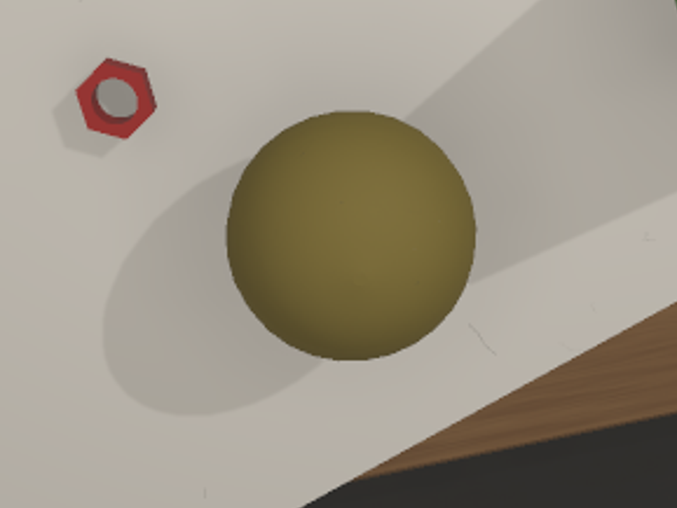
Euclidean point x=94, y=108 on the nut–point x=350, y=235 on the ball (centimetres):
7.7
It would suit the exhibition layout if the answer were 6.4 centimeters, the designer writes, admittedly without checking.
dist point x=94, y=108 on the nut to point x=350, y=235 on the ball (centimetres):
7.7
